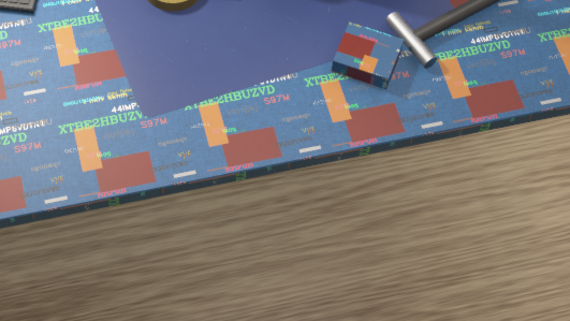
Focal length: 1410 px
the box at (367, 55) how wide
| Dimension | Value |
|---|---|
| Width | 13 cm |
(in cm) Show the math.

True size = 13.0 cm, as given
No estimate is needed, so the answer is 13.0 cm.
